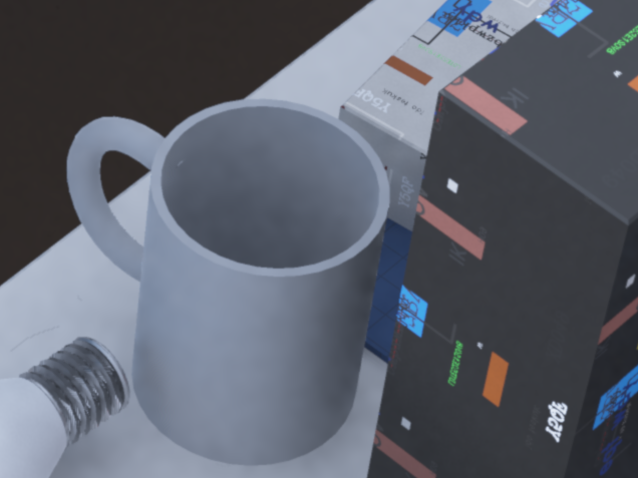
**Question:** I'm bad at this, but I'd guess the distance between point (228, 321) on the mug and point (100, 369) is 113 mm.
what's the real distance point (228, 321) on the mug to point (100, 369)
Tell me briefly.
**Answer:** My estimate is 46 mm.

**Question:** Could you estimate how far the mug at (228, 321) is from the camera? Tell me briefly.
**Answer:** Looks like 983 mm.

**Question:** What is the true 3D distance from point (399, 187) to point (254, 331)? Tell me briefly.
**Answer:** I'd say 119 mm.

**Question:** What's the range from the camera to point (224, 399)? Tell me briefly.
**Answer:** I'd estimate 1009 mm.

